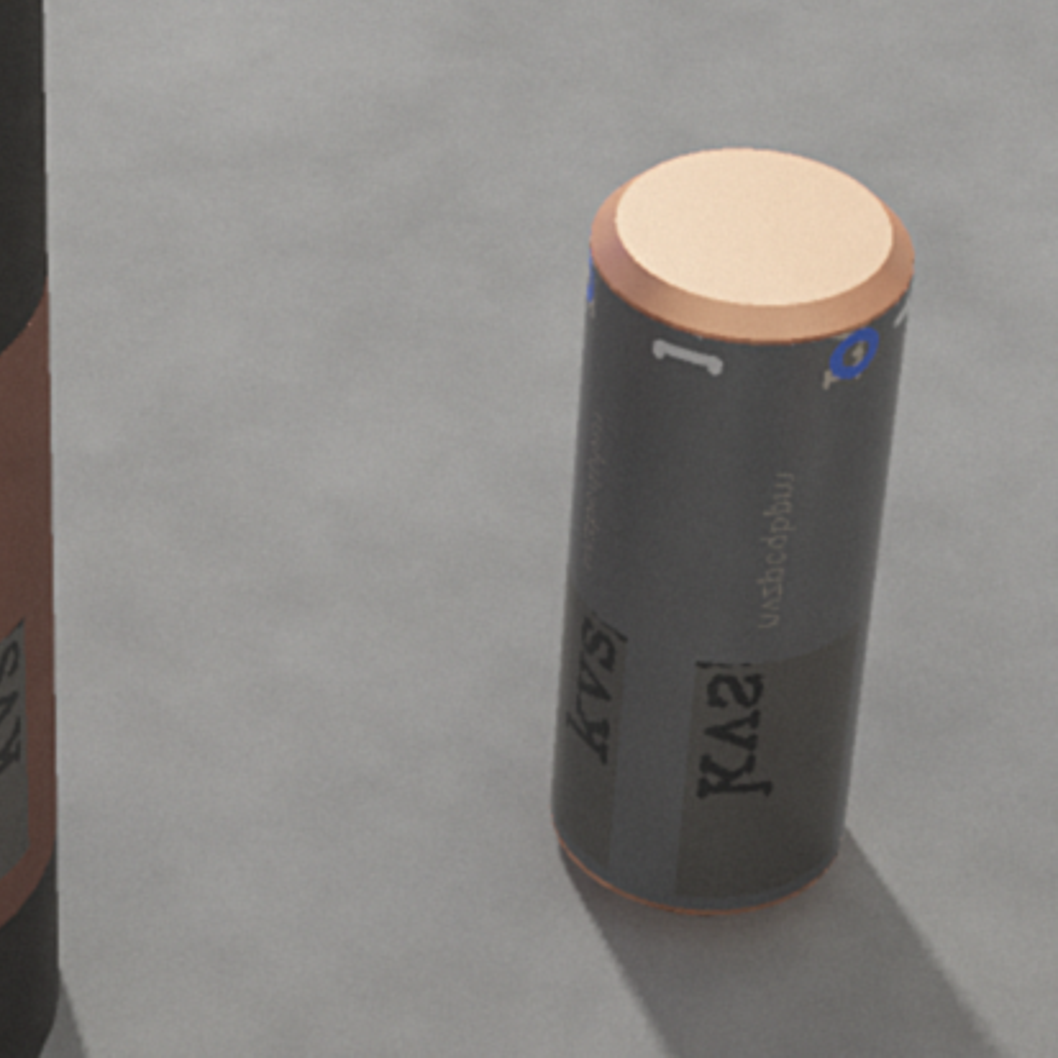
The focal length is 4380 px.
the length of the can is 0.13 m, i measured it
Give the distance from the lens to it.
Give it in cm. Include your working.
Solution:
Real span ≈ 13.0 cm (from the question)
Endpoints: (697, 914), (760, 153)
Apparent span = √((760 - 697)² + (914 - 153)²) = 764 px
Distance from the camera = focal length × real span / apparent span = 4380 × 13.0 / 764 = 74.5 cm
